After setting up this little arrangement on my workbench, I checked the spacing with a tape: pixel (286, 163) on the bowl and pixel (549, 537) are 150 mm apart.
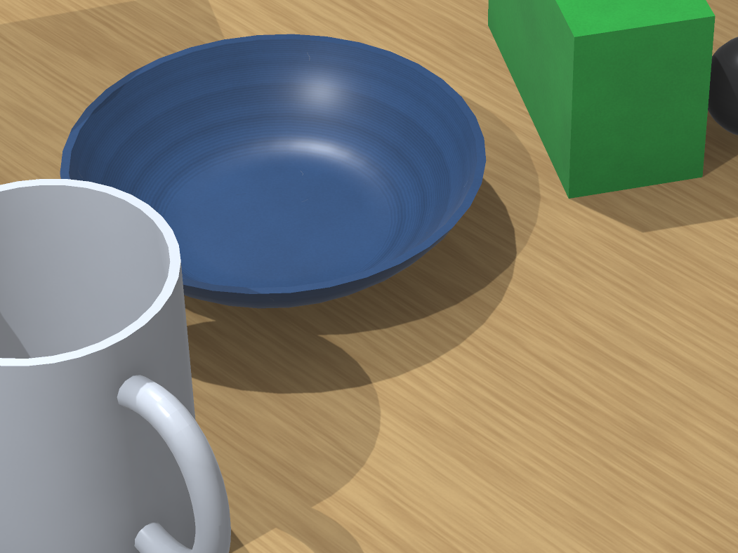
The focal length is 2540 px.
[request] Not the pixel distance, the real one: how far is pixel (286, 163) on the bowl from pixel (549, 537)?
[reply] Straight line: 150 mm.
